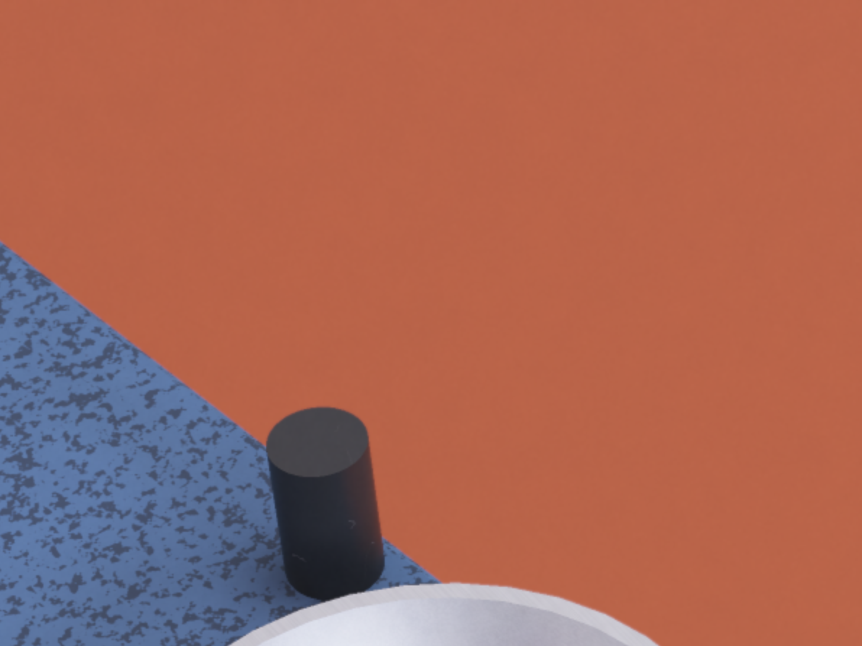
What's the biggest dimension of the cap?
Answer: 3 cm
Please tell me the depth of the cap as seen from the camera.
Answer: 71.2 cm
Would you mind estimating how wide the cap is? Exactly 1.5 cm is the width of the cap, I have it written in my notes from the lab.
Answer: 1.5 cm
